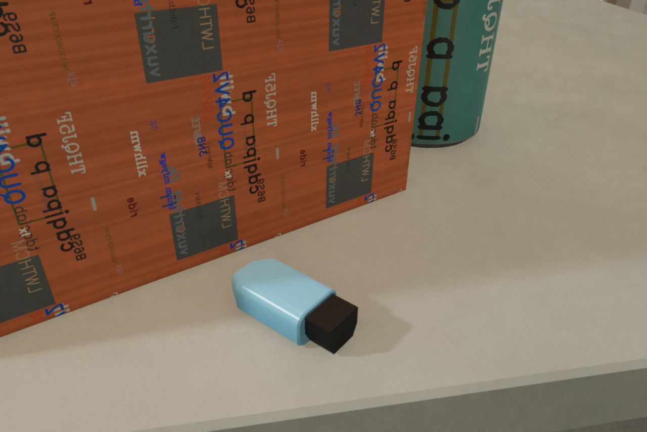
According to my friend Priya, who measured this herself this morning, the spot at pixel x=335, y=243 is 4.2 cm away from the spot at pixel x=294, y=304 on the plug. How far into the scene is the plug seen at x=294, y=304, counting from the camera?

12.3 cm

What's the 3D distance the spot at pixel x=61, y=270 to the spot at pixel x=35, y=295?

0.8 cm

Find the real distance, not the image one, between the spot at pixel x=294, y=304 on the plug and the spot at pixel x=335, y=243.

4.2 cm

